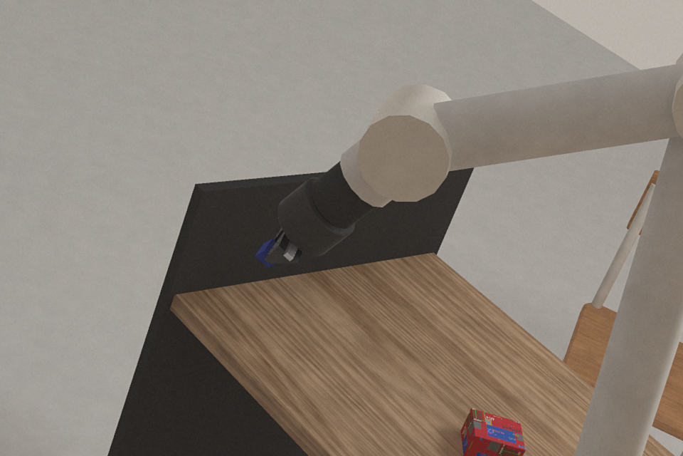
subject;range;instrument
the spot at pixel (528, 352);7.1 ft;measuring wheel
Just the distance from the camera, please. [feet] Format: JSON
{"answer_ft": 7.1}
